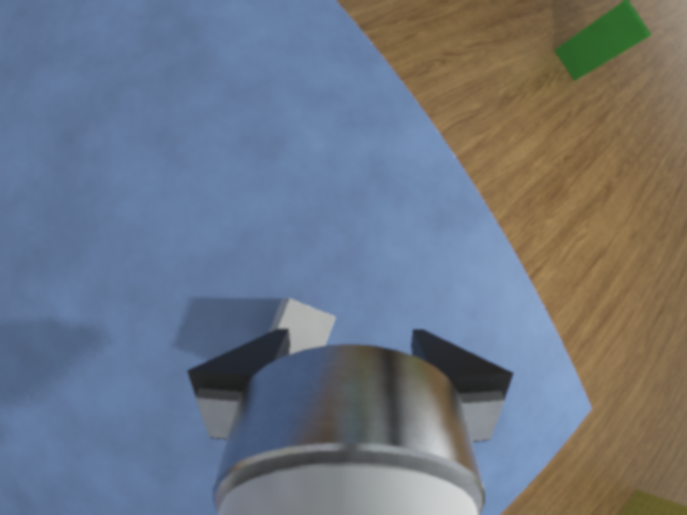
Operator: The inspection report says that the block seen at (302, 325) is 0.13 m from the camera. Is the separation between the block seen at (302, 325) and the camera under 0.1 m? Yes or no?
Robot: no
